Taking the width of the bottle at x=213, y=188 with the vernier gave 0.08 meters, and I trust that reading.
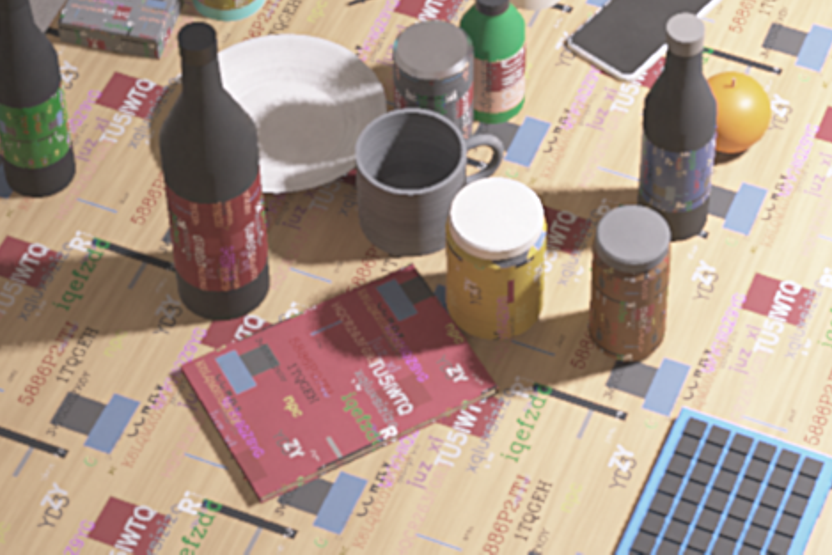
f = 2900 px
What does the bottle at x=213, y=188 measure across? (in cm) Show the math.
True size ≈ 8.0 cm (your figure)
There's nothing to calculate: the width is 8.0 cm.
